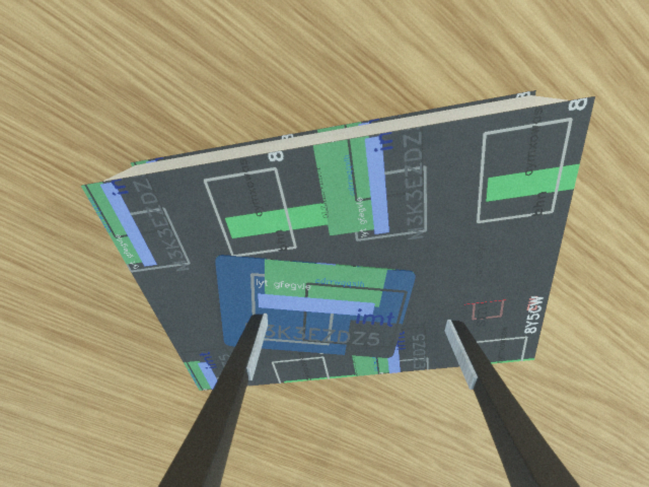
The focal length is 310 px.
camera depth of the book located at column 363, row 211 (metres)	0.119
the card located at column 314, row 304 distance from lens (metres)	0.141
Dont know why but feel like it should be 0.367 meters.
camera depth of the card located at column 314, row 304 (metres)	0.141
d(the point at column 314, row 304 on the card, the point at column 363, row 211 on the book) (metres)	0.05
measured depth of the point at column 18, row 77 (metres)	0.129
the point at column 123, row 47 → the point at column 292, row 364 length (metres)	0.161
